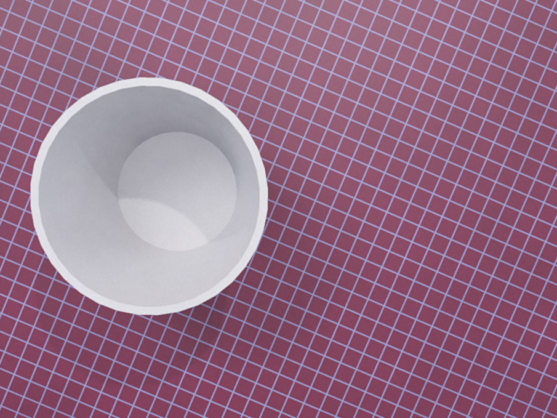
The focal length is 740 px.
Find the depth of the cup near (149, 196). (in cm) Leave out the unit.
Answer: 35
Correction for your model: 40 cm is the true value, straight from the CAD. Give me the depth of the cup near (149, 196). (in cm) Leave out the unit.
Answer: 40
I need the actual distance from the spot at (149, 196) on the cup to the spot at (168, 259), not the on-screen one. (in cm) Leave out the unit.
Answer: 4
